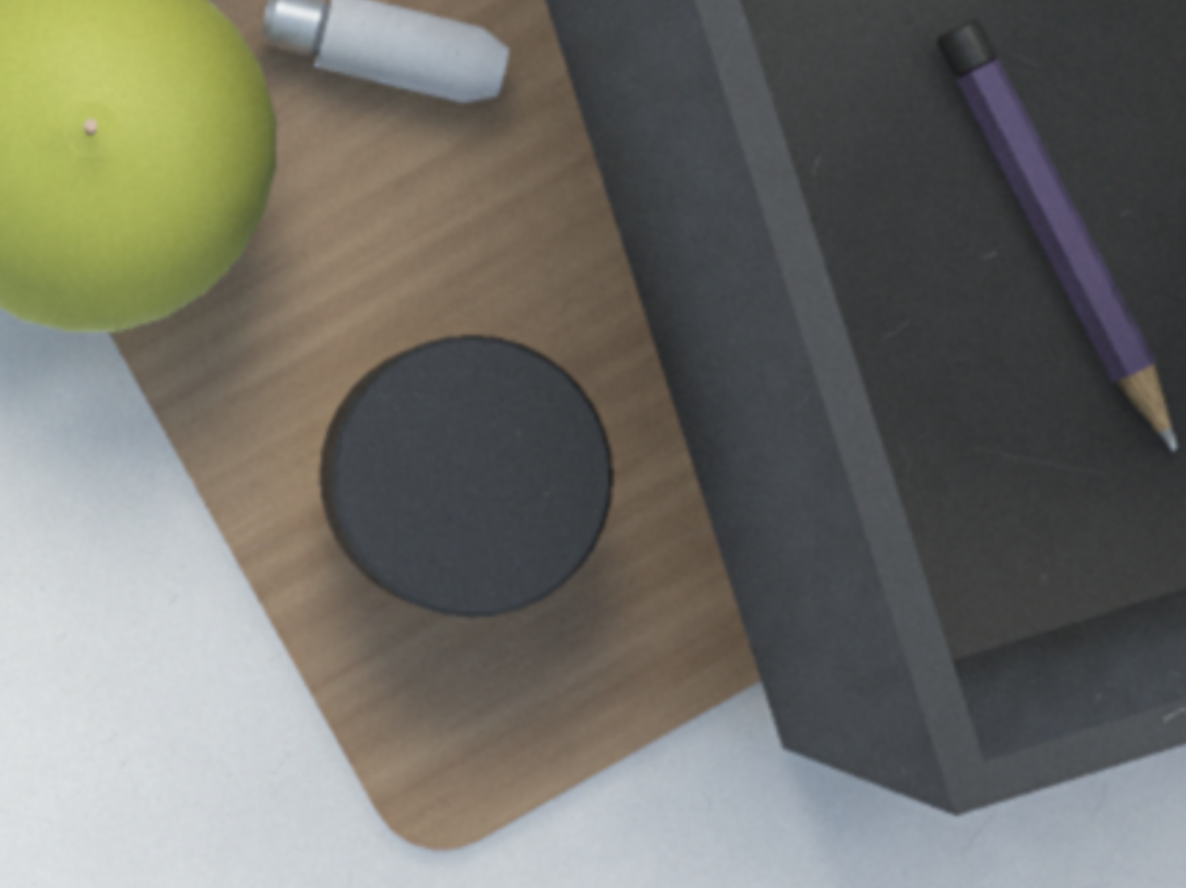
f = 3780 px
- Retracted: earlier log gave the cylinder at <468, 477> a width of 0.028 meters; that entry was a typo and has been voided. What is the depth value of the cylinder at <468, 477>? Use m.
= 0.816
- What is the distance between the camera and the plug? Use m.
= 0.85
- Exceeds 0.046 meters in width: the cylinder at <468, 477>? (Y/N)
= Y
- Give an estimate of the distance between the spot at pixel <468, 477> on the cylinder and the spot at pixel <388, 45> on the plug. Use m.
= 0.102
